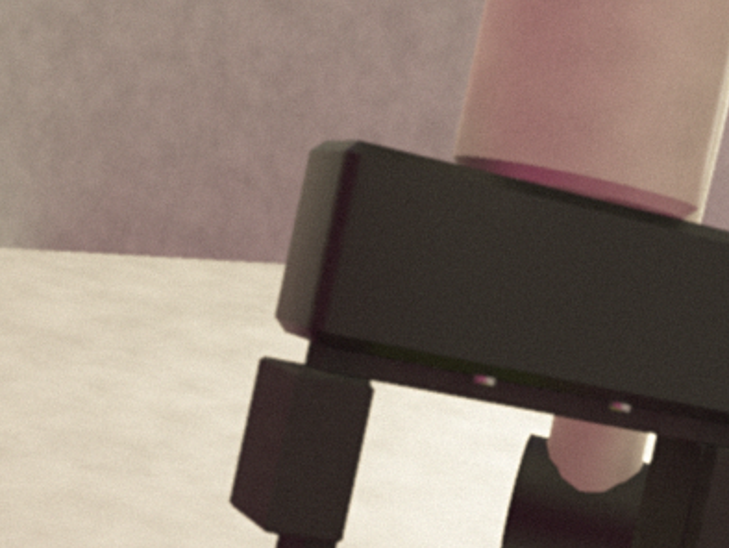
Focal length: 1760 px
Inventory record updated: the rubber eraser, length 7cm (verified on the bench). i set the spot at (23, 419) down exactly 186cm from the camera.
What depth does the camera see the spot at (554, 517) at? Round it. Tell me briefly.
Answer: Depth: 105cm.
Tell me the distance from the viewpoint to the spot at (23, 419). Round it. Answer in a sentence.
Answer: It's 186cm away.
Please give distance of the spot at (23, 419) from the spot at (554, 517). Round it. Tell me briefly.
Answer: Straight line: 94cm.
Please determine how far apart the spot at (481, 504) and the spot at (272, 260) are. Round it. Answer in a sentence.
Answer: It comes to 430cm.
